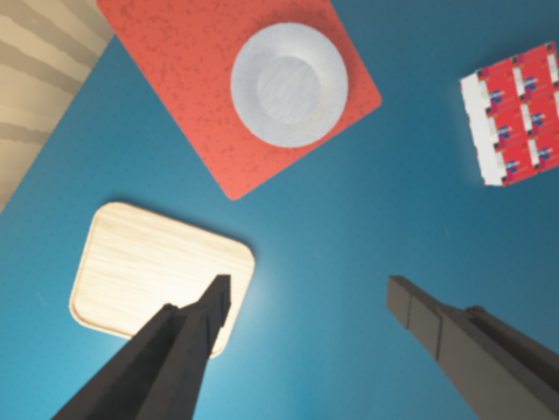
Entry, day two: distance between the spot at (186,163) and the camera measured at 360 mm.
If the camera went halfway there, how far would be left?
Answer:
It works out to 180 mm.
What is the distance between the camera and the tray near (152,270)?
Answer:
376 mm from the camera.
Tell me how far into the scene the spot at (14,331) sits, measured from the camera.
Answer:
It's 378 mm away.
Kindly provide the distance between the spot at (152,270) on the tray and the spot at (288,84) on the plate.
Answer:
I get 350 mm.
